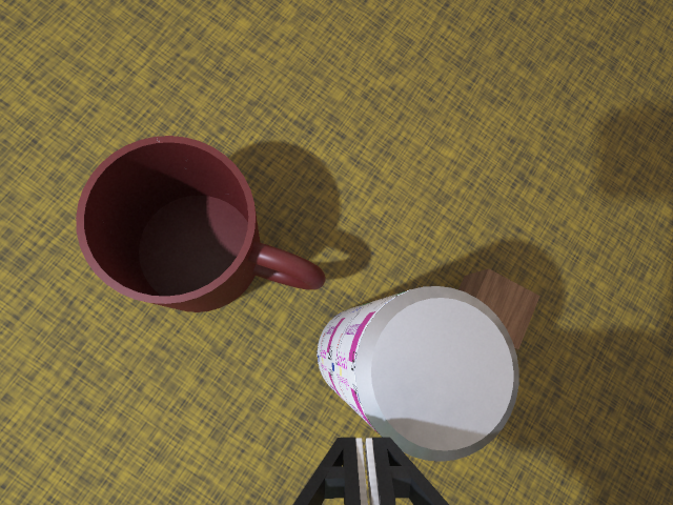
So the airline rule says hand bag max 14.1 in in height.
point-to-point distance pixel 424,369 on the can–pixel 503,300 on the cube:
5.2 in
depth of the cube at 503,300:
9.9 in
